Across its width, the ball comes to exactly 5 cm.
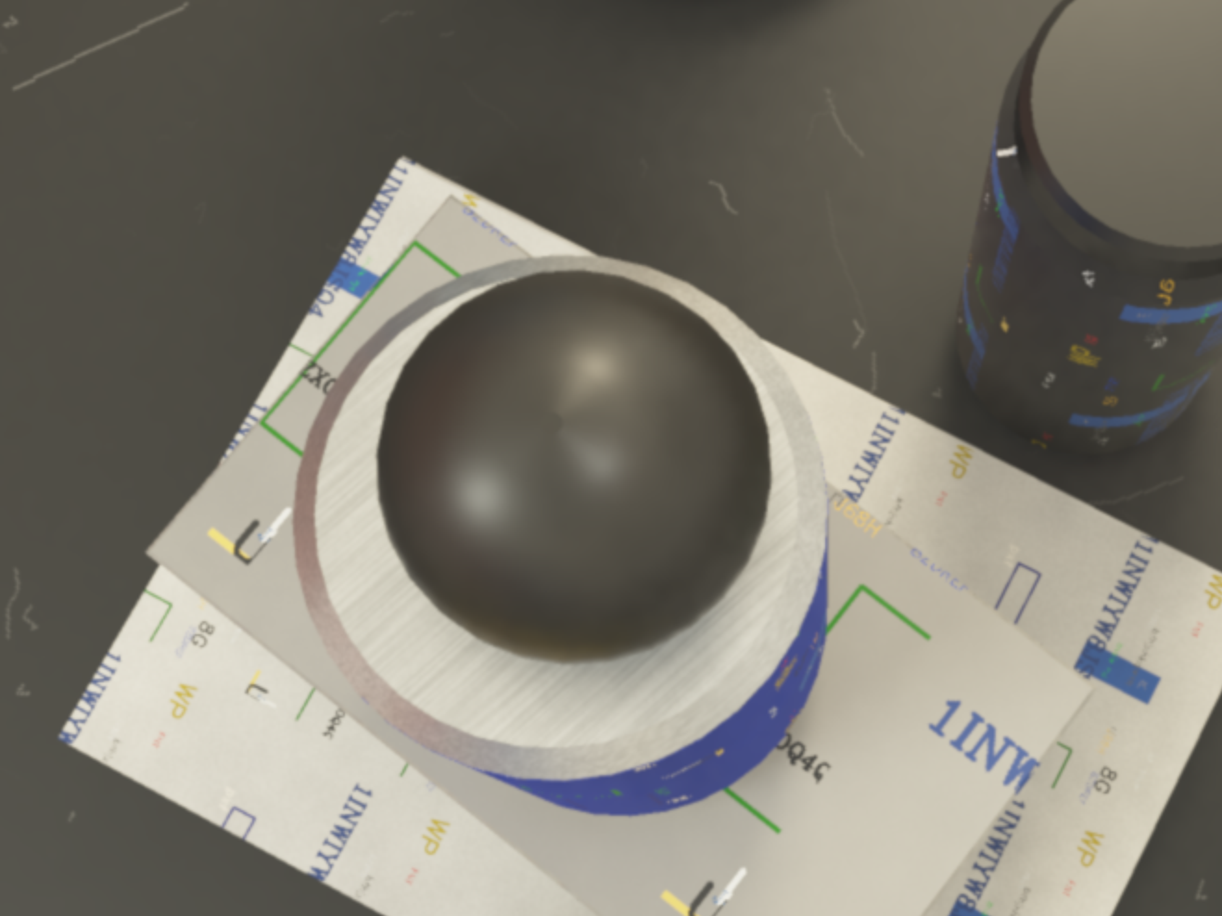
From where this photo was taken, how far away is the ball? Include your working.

Real span = 5.0 cm (given)
Endpoints: (390, 393), (756, 540)
Span in pixels = sqrt((756 - 390)^2 + (540 - 393)^2) = 394 px
Focal length: about 2180 px
Distance from the camera = focal length * real span / span in pixels = 2180 * 5.0 / 394 = 27.7 cm
